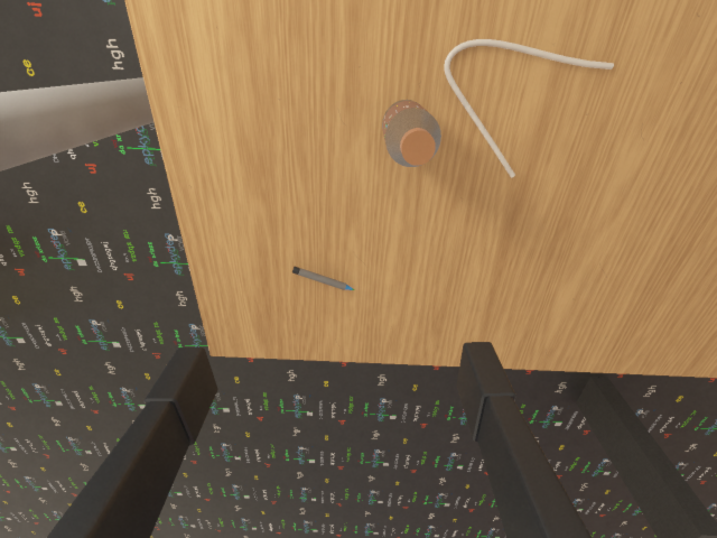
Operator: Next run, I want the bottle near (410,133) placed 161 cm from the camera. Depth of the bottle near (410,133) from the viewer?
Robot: 31 cm
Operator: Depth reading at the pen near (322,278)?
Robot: 52 cm
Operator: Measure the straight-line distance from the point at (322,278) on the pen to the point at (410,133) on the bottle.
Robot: 27 cm
